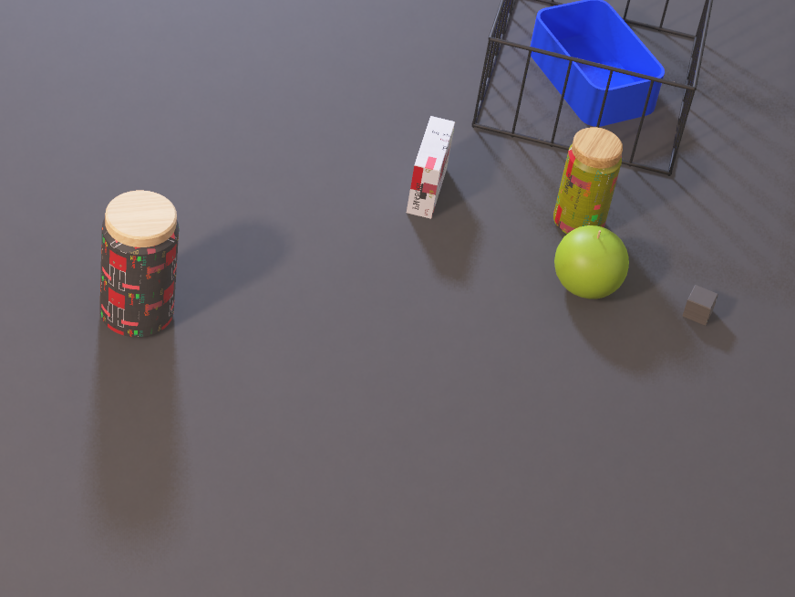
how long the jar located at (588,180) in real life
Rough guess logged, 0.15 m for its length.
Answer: 0.12 m
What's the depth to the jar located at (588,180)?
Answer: 2.14 m
